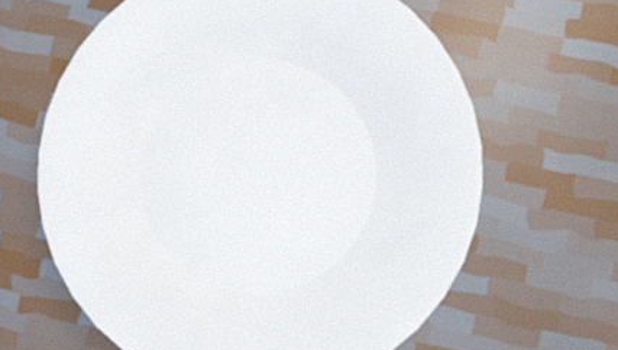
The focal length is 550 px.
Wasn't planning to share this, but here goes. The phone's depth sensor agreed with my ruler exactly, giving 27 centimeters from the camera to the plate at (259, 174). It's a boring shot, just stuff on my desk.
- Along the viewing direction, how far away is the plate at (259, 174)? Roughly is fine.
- 27 centimeters
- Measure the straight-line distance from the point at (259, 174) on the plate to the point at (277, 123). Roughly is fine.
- 3 centimeters
